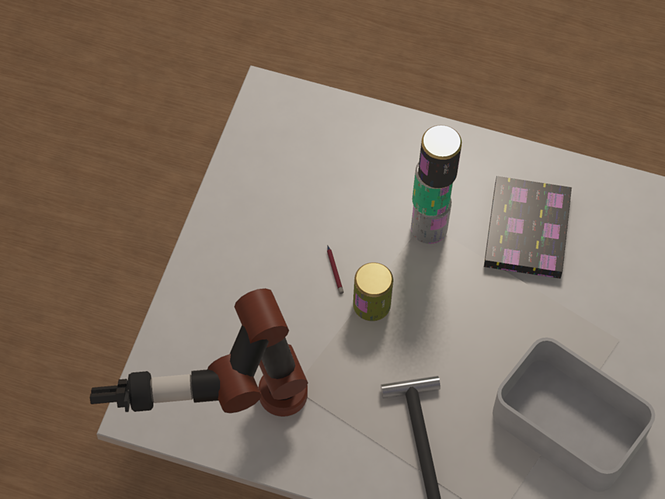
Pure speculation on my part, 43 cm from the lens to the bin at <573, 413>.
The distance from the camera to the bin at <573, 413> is 300 cm.
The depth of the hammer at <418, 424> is 296 cm.
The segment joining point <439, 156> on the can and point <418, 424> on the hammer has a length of 50 cm.
